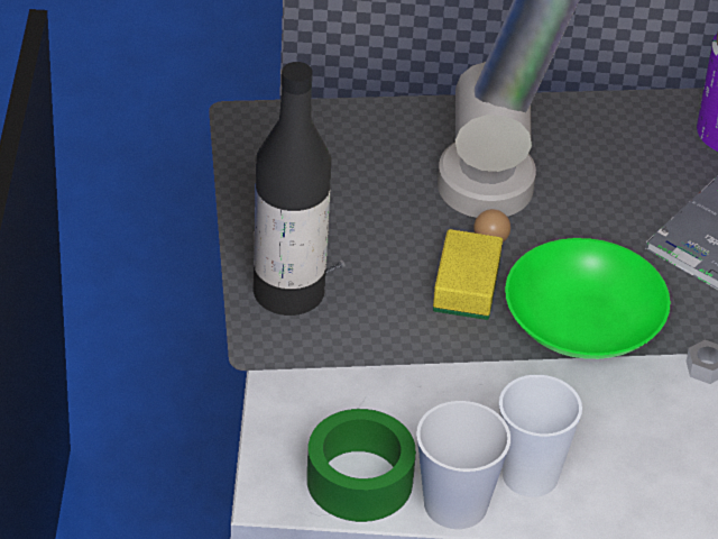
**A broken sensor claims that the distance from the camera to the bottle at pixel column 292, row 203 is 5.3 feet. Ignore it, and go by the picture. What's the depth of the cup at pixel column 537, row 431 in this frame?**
~8.1 feet.

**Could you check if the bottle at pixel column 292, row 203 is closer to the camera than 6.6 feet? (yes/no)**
No.

